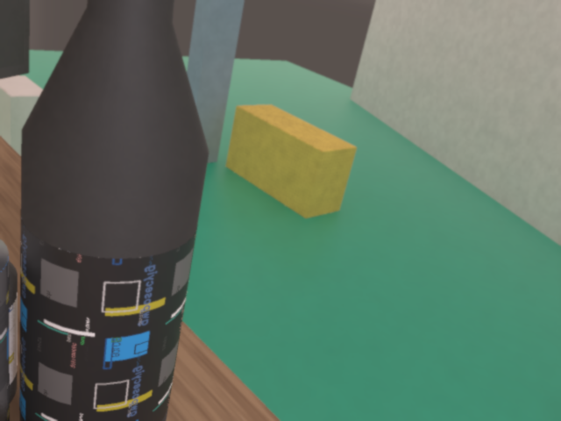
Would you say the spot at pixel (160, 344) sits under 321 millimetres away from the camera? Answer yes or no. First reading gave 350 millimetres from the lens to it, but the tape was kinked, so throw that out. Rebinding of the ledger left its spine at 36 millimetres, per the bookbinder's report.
Yes.
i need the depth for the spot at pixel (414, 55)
4271 millimetres.
